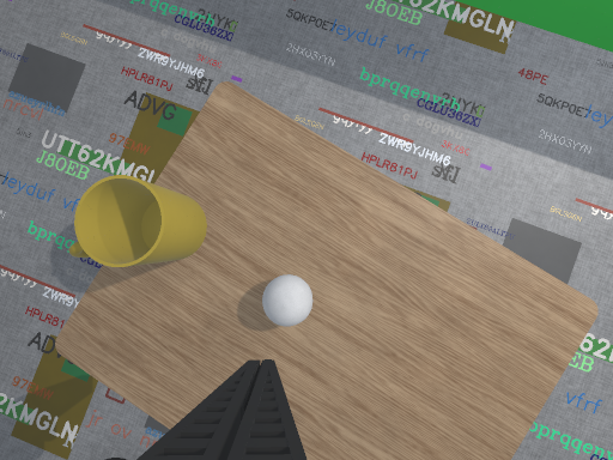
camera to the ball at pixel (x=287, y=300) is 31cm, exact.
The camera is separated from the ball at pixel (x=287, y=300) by 31cm.
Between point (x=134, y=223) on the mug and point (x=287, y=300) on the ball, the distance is 20.9cm.
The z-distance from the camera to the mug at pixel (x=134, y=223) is 35.8cm.
